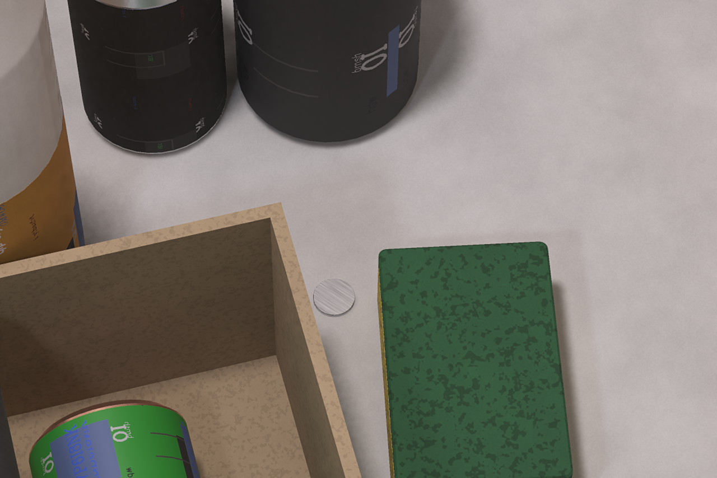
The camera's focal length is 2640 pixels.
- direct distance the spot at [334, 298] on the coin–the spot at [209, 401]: 7.4 centimetres
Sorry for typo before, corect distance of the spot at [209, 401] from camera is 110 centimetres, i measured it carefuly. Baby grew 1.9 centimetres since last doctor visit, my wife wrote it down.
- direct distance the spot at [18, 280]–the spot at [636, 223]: 29 centimetres
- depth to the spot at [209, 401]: 110 centimetres
